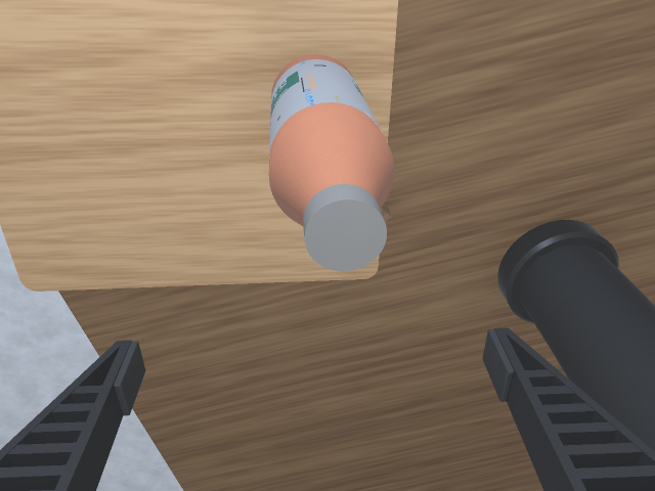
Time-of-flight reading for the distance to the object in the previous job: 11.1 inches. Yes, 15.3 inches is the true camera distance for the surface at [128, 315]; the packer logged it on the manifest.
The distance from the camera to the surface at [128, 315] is 15.3 inches.
